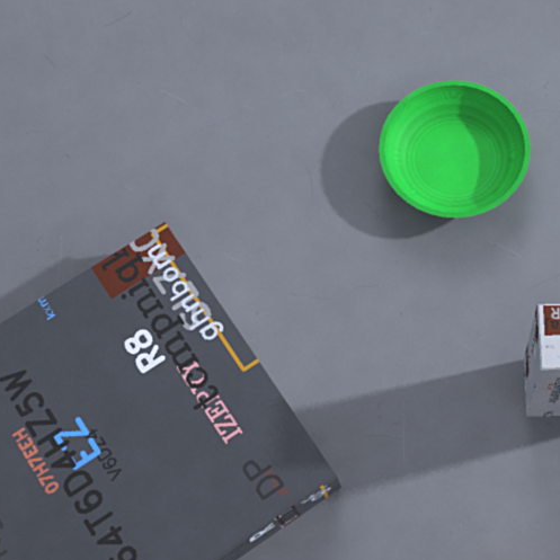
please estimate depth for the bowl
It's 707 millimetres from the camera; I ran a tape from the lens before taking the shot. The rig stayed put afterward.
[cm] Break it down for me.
Depth ≈ 70.7 cm (given)
There's nothing to calculate: the depth is 70.7 cm.
